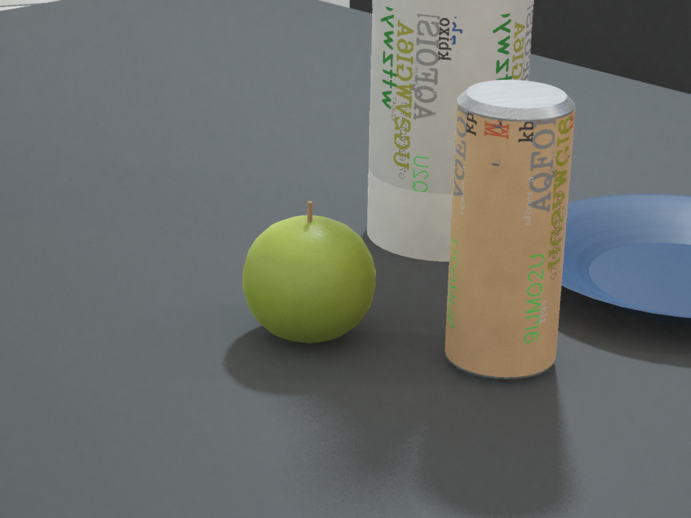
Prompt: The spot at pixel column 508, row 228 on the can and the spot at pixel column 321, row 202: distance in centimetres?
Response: 26.9

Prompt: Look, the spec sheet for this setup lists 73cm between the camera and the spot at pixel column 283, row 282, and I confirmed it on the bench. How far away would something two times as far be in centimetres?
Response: 146

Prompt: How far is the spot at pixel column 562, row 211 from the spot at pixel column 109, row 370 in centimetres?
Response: 22.5

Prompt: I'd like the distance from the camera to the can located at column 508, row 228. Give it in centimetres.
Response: 69.3

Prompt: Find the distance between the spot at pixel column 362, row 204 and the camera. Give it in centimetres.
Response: 94.5

